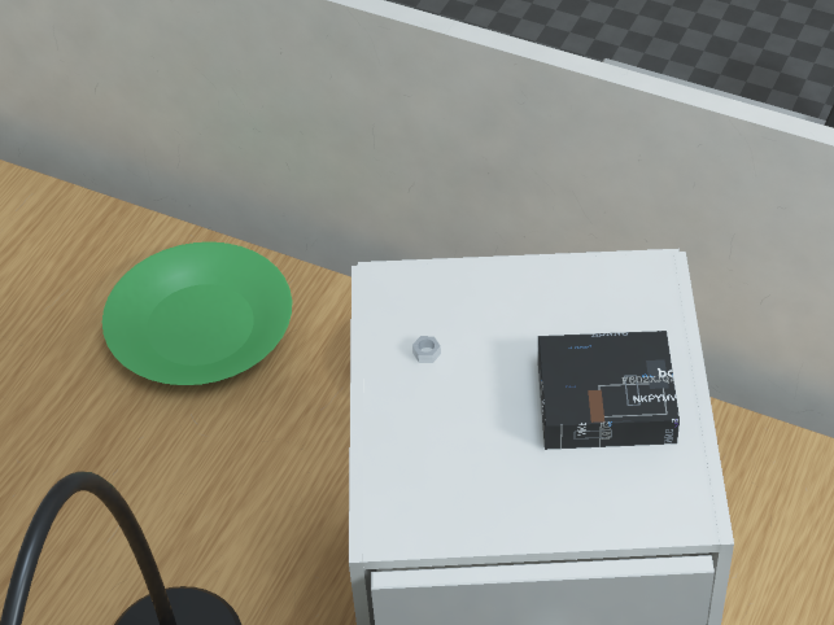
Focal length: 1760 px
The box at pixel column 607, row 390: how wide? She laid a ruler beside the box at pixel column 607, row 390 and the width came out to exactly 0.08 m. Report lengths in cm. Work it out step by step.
Physical size = 8.0 cm (as stated)
There's nothing to calculate: the width is 8.0 cm.
